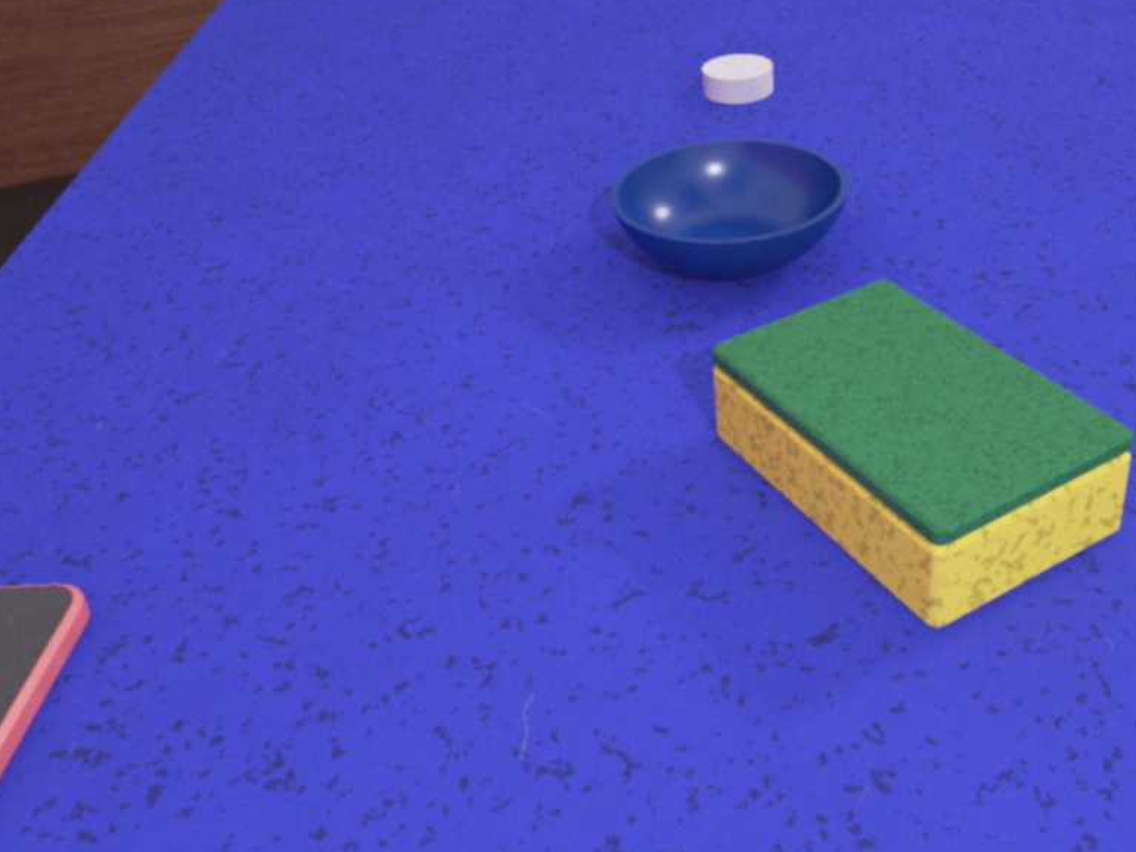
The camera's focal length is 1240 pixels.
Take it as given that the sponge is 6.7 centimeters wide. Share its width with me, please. I'll go with the given 6.7 centimeters.
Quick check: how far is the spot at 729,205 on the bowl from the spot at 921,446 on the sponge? I get 19.1 centimeters.
